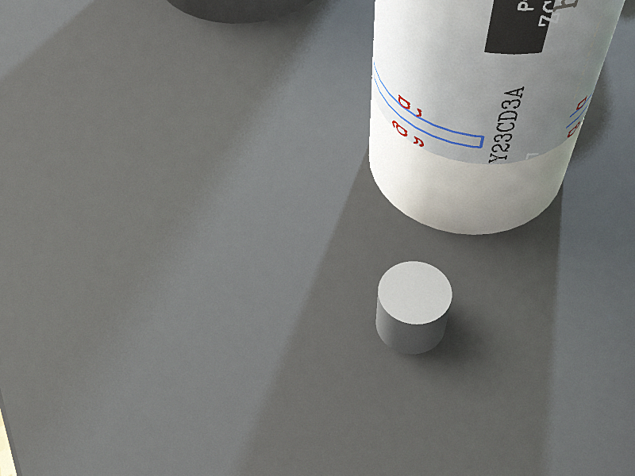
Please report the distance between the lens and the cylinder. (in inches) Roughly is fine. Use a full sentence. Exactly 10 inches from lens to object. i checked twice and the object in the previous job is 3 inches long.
The camera sees the cylinder at a depth of 10 inches.
